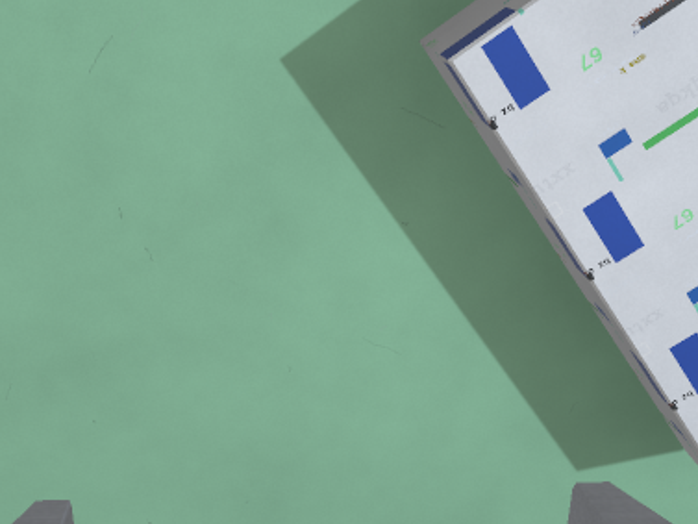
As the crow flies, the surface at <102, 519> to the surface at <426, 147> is 17.3 cm.
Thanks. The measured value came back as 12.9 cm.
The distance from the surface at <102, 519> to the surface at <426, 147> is 12.9 cm.
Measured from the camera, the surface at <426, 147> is 18.8 cm away.
